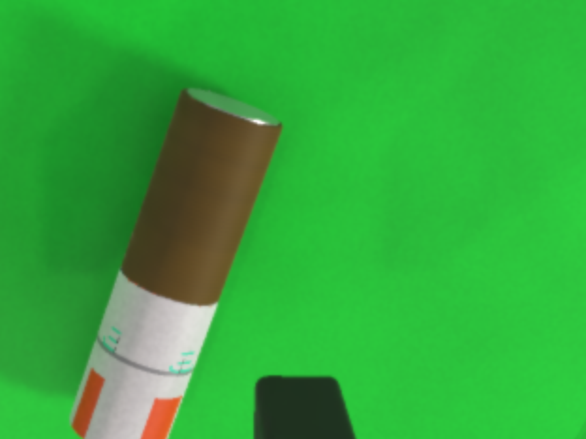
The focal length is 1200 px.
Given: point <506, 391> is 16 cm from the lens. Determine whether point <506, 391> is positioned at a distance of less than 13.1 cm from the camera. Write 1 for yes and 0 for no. 0
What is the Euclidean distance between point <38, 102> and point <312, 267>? about 4 cm
